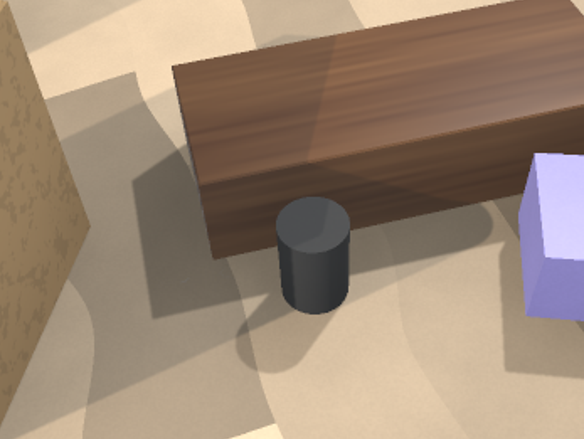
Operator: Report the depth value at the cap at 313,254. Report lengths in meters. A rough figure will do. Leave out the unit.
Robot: 0.18
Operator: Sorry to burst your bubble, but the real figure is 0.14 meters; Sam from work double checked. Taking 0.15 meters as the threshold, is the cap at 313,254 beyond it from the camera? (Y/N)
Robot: N.
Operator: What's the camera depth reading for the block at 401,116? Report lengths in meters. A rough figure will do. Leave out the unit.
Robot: 0.16
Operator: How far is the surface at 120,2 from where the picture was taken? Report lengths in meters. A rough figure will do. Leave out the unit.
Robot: 0.23
